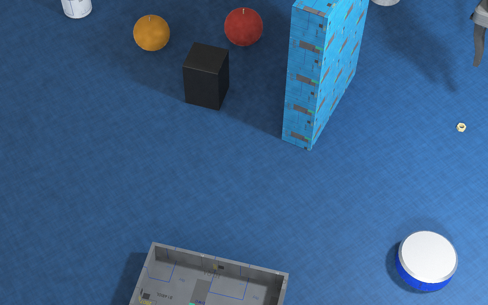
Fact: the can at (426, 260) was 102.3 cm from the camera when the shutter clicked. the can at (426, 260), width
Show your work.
Depth = 102.3 cm (from the question)
Opposite edges: (399, 247), (453, 274)
Size in pixels = sqrt((453 - 399)^2 + (274 - 247)^2) = 60 px
Focal length ≈ 720 px
Actual size = depth * size in pixels / focal length = 102.3 * 60 / 720 = 8.5 cm
